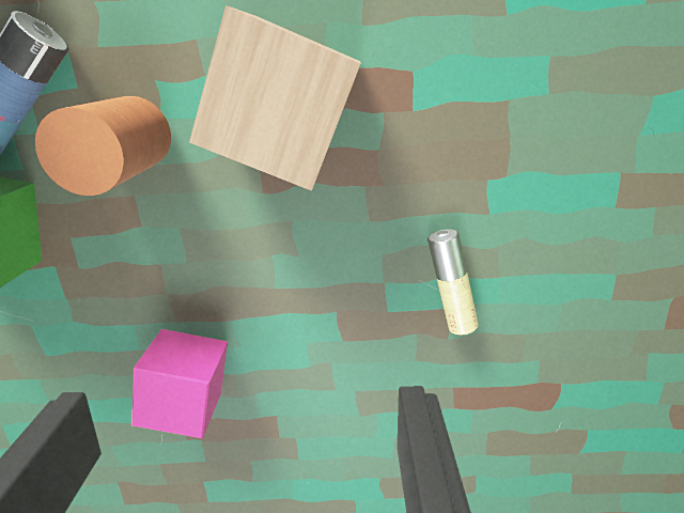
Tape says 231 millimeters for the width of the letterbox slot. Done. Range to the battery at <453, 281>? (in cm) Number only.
21.8

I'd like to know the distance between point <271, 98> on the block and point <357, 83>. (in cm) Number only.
5.4

